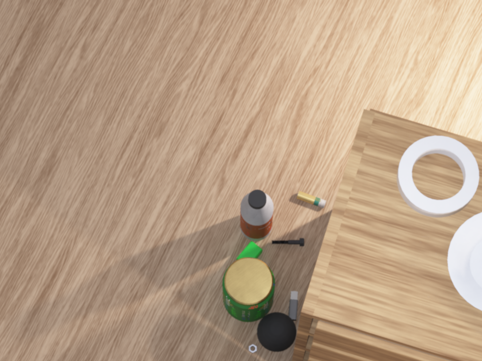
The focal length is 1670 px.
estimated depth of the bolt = 288 cm
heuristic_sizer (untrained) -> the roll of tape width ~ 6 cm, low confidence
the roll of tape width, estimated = 11 cm
